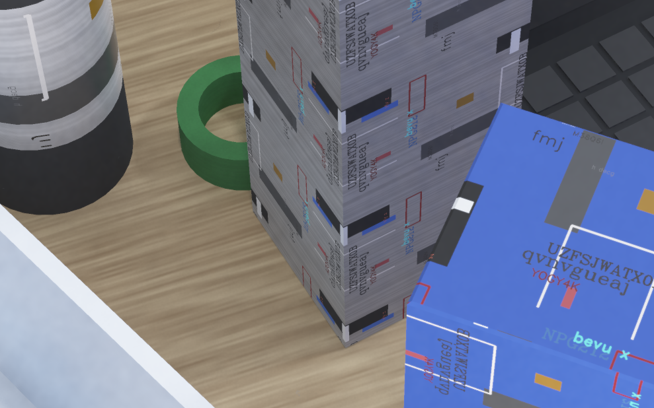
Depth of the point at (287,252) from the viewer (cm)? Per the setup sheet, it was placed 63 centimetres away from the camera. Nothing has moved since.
63 centimetres

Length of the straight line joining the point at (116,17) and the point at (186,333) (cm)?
12.9 centimetres

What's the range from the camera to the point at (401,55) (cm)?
51.4 centimetres

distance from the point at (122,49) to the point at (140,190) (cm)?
5.9 centimetres

